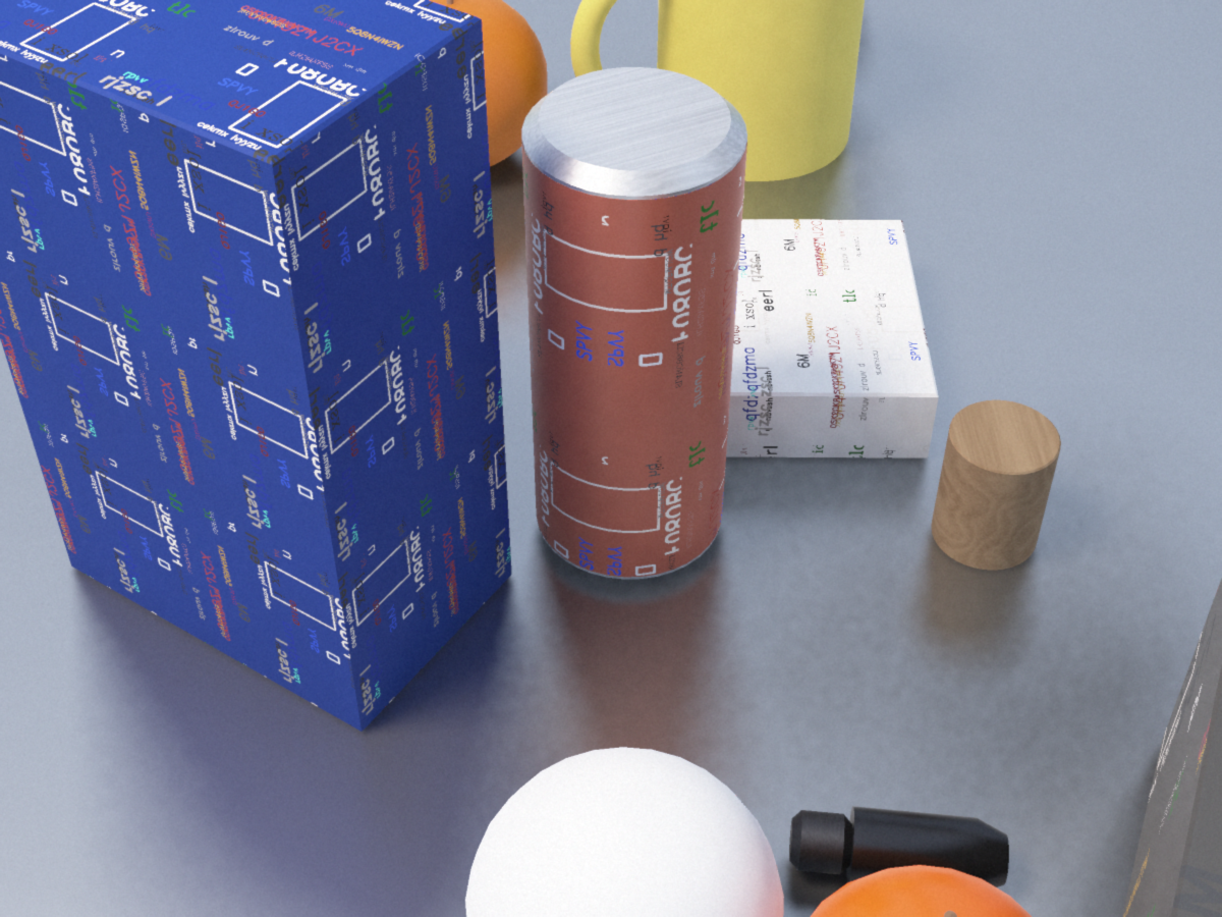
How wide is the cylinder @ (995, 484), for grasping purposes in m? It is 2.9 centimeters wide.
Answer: 0.029
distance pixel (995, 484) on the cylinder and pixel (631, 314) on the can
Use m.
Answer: 0.117
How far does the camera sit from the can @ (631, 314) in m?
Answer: 0.403
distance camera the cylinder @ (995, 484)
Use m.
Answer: 0.453
